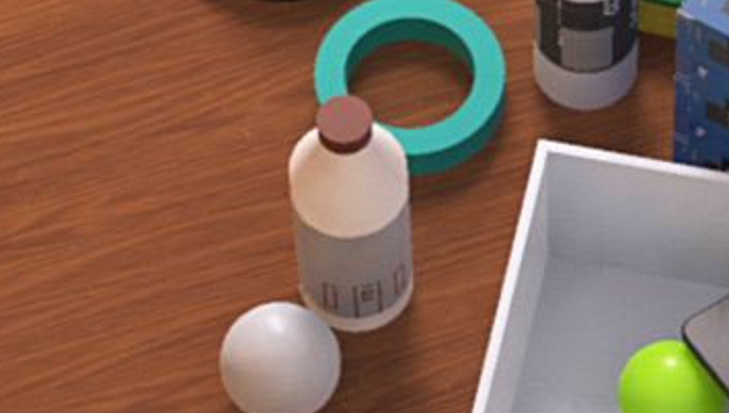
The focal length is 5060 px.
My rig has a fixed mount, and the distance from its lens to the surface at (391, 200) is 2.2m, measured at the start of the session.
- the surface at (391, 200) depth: 2.2m
